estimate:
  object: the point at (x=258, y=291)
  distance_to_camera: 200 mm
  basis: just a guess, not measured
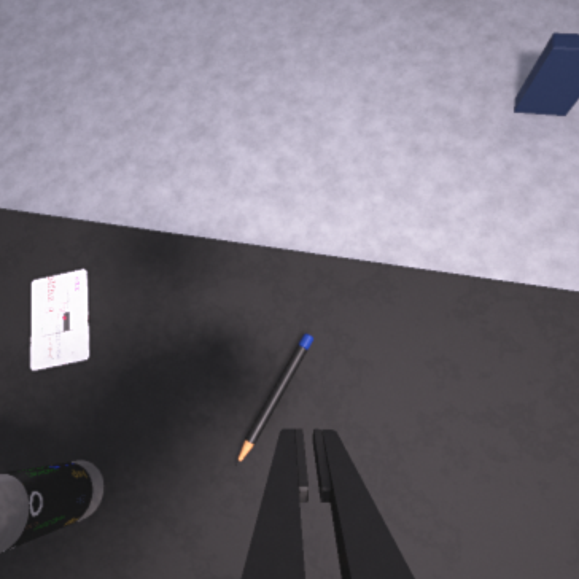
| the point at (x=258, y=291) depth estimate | 332 mm |
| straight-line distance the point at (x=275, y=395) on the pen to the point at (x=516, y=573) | 200 mm |
